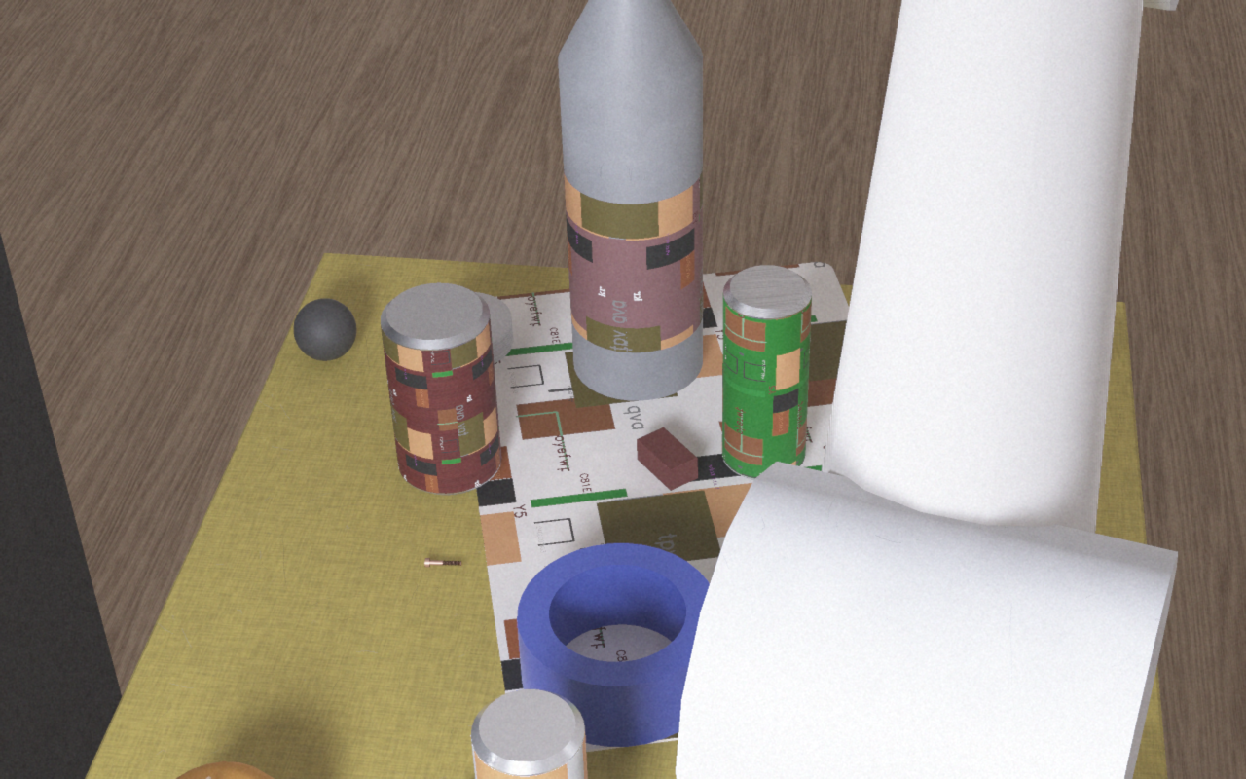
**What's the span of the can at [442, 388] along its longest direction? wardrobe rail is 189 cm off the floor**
13 cm

